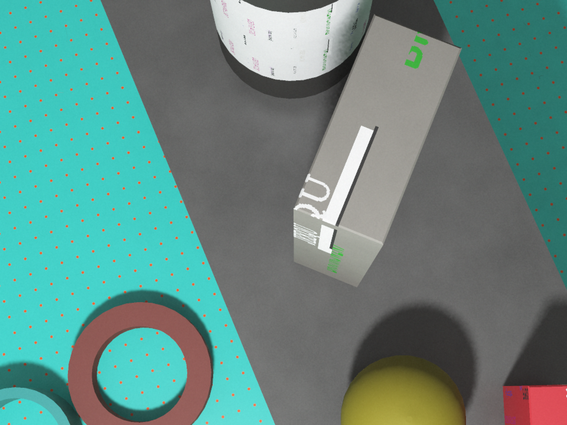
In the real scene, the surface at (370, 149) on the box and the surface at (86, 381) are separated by 50 cm, point to point.
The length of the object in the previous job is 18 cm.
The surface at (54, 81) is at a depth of 96 cm.
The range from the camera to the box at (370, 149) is 46 cm.
